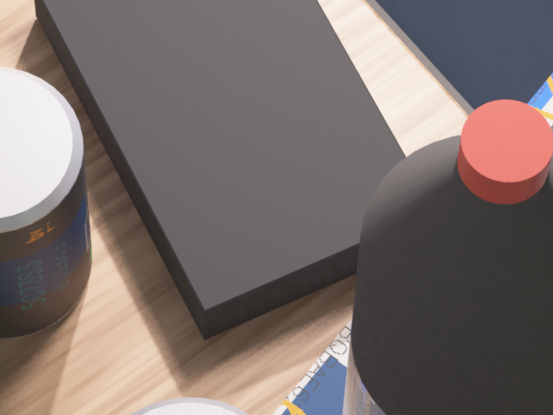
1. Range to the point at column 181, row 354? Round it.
I'd estimate 130 cm.
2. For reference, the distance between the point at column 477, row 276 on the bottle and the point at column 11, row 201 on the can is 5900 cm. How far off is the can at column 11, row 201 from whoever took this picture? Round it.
About 121 cm from the camera.
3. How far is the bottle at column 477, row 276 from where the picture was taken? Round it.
The camera is 103 cm from the bottle at column 477, row 276.
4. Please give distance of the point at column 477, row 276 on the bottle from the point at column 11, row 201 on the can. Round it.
That 5900 cm doesn't fit this picture. I'd estimate 25 cm.
